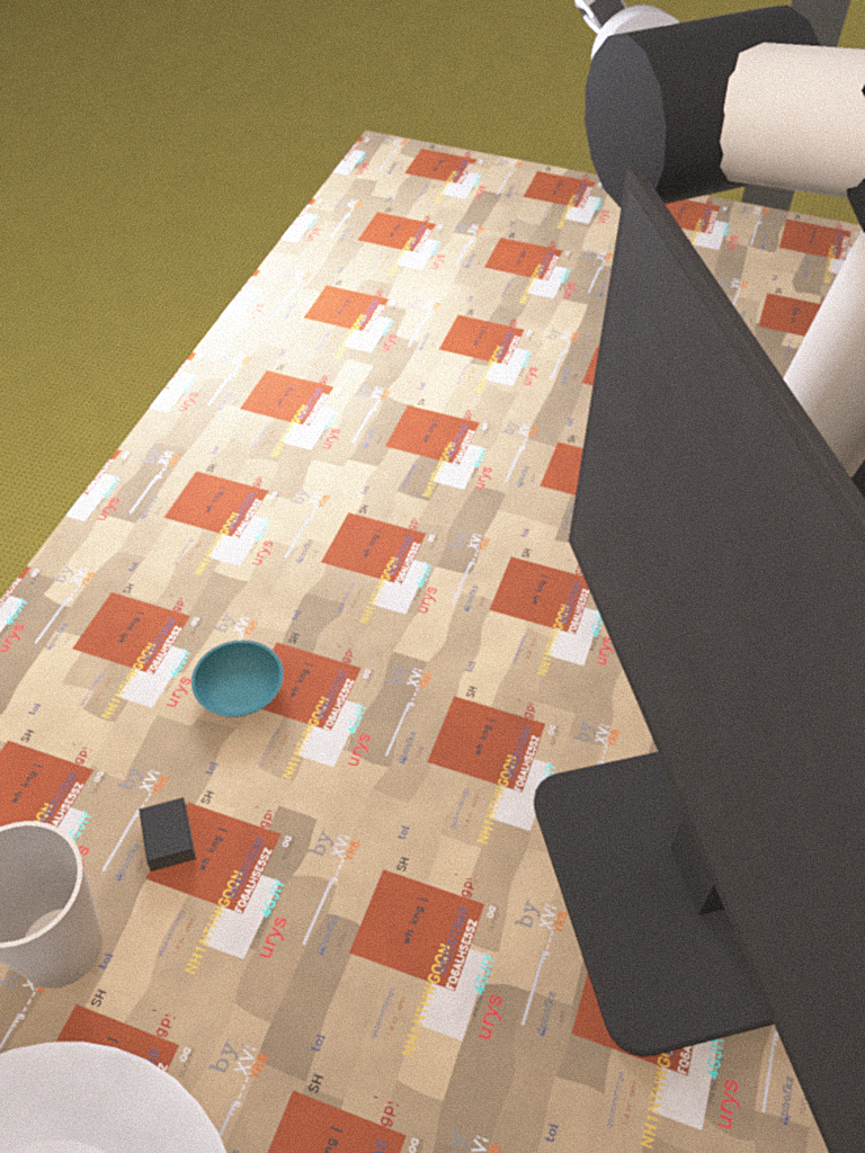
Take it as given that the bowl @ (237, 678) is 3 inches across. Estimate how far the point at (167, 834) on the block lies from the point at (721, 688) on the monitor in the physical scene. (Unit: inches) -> 17.1 inches
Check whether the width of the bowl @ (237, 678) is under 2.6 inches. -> no
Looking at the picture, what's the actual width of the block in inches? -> 1.4 inches
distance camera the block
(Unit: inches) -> 32.4 inches
